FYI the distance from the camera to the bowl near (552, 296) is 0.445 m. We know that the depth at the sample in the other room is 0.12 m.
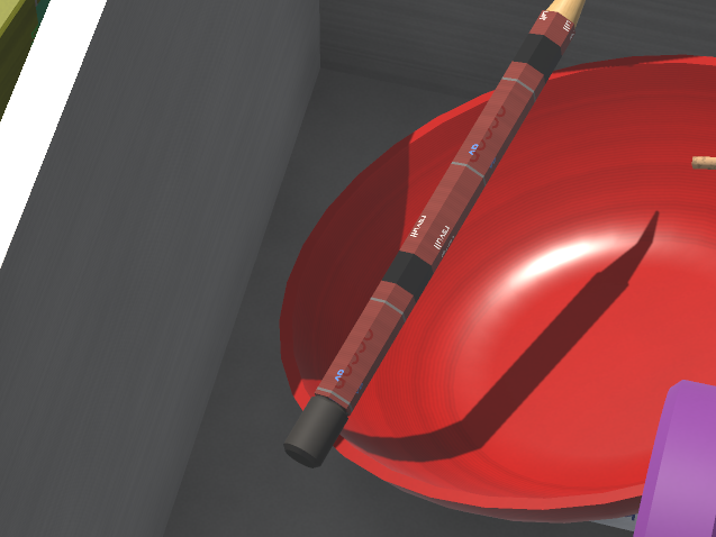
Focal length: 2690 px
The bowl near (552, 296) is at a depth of 0.445 m.
